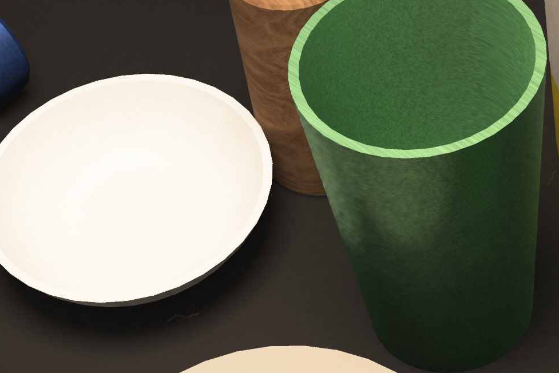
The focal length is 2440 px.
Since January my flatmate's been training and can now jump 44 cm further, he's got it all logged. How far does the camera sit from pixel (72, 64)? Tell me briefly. 85.9 cm from the camera.
